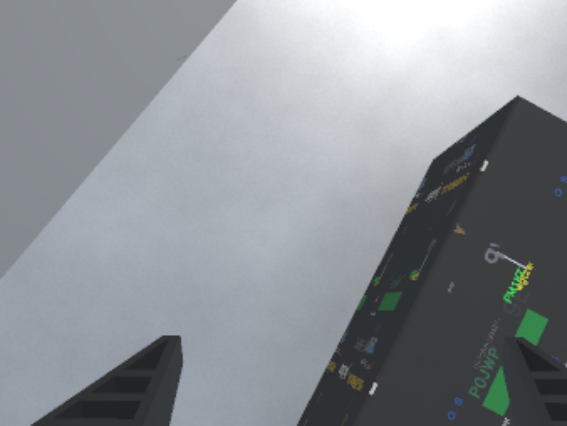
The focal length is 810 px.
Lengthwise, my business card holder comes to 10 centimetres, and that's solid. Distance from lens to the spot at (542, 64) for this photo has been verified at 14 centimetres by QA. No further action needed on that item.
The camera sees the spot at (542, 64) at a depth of 14 centimetres.
